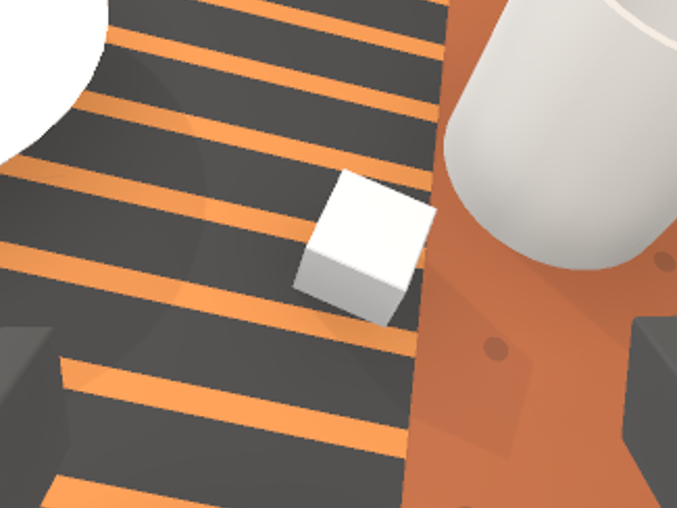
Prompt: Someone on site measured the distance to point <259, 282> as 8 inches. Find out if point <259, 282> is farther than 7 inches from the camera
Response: Yep.

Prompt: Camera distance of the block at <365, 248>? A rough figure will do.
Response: Approximately 7 inches.

